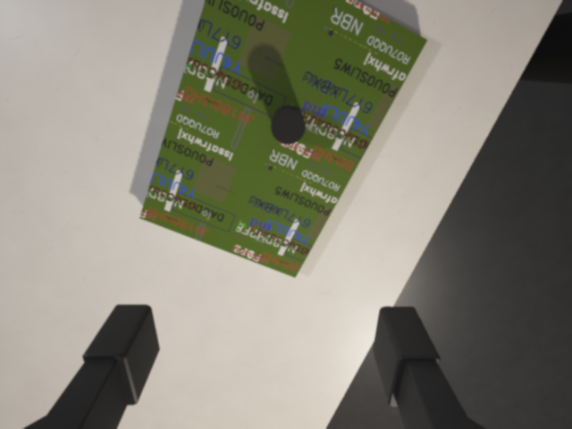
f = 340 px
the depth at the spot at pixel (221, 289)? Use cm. 38 cm.
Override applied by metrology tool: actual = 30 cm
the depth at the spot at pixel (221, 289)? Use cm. 30 cm.
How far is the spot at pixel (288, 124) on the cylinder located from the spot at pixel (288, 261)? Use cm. 11 cm.
